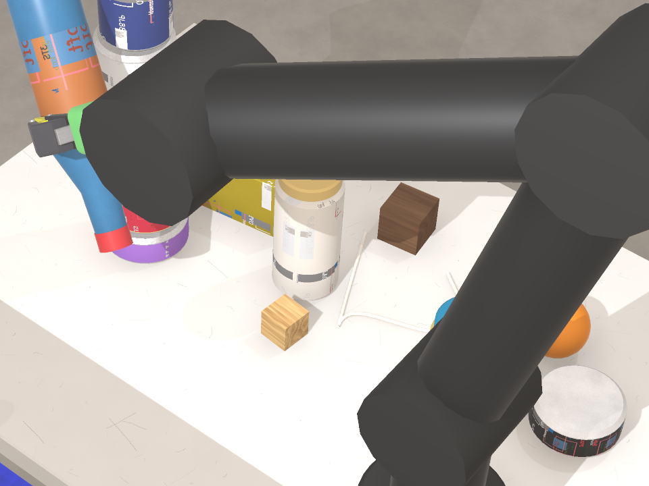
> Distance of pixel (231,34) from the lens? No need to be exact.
44 inches
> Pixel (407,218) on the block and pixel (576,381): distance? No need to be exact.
10 inches
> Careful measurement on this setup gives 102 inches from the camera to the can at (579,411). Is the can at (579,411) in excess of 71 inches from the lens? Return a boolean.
True
